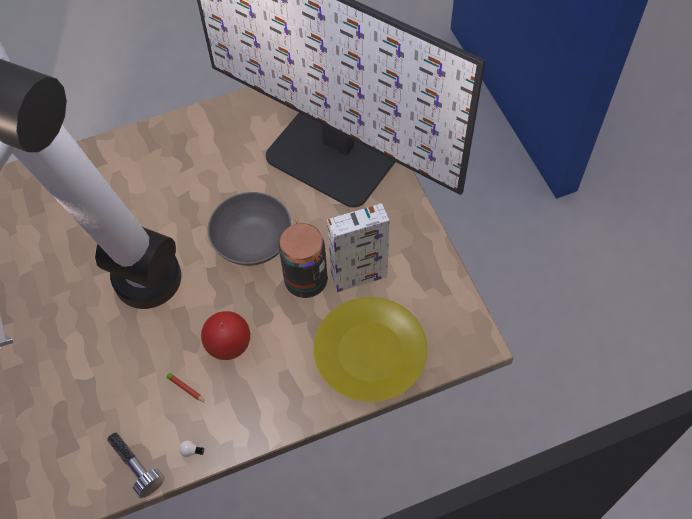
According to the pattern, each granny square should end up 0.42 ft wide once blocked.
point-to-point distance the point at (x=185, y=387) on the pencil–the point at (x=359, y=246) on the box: 1.2 ft.
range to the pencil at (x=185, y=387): 4.8 ft.
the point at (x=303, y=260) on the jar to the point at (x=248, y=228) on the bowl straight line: 0.7 ft.
